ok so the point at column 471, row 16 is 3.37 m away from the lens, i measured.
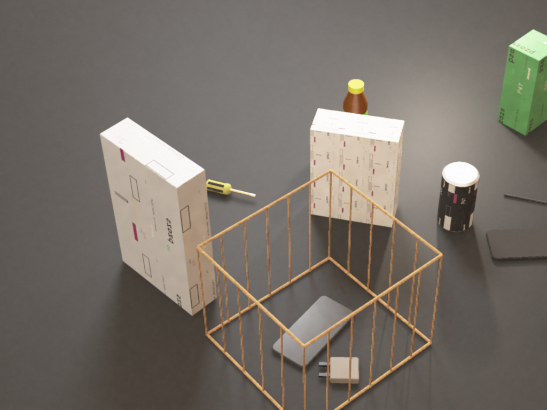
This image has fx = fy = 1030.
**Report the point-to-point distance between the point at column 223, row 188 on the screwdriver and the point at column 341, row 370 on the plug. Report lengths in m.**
0.67 m

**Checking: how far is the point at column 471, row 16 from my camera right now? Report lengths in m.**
3.37 m

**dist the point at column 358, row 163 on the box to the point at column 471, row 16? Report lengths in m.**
1.06 m

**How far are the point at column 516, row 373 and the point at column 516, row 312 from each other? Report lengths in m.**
0.18 m

